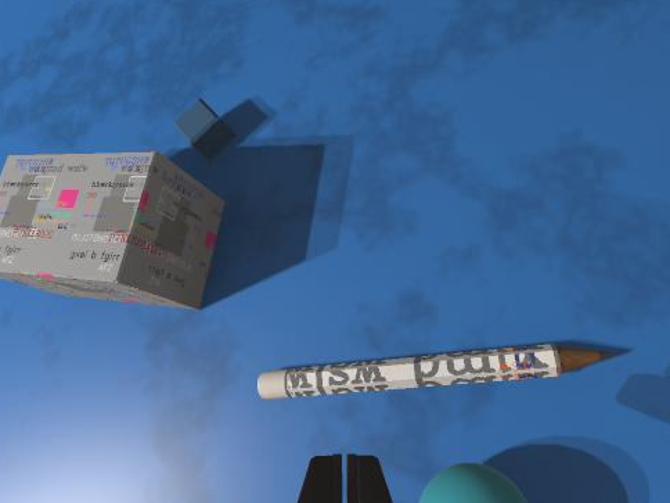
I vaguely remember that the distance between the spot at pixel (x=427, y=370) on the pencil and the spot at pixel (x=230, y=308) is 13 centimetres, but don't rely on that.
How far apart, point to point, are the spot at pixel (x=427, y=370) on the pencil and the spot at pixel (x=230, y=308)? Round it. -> Close to 10 centimetres.
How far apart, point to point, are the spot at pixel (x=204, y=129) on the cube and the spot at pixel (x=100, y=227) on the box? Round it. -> The distance is about 7 centimetres.
